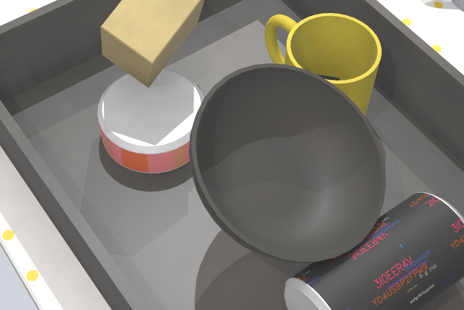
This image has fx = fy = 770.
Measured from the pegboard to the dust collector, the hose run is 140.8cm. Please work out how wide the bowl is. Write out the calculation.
Depth ≈ 50.0 cm
Opposite edges: (203, 98), (370, 231)
Span in the image = √((370 - 203)² + (231 - 98)²) = 213 px
True span = depth · span in the image / focal length = 50.0 · 213 / 770 = 13.8 cm
